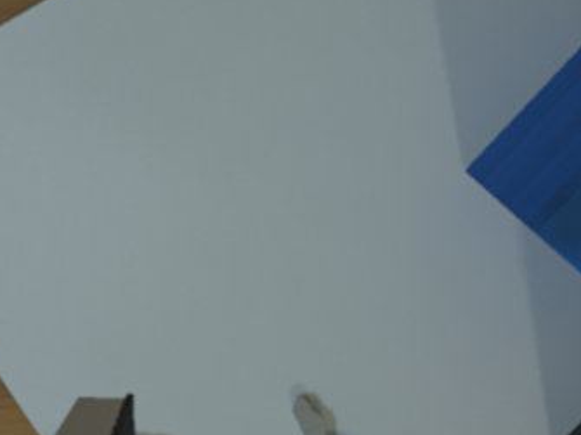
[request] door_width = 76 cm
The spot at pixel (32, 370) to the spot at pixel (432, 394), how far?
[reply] roughly 13.1 cm
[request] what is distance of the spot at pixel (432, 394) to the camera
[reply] roughly 24.4 cm
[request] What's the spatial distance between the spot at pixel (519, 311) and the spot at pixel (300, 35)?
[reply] roughly 10.8 cm
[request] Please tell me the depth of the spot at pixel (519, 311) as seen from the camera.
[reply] roughly 23.6 cm
